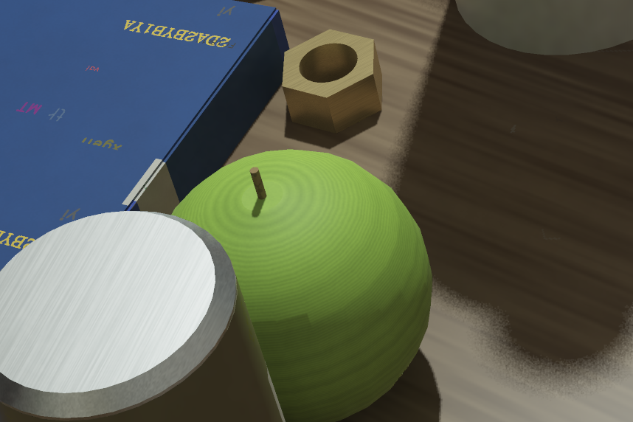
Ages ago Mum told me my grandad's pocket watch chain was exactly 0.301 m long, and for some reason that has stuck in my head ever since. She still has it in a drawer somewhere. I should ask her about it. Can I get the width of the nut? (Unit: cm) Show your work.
Distance from the camera ≈ 64.8 cm
Edges: (284, 93), (380, 69)
Span in the image = √((380 - 284)² + (93 - 69)²) = 99 px
Focal length ≈ 1870 px
Actual span = distance from the camera · span in the image / focal length = 64.8 · 99 / 1870 = 3.4 cm
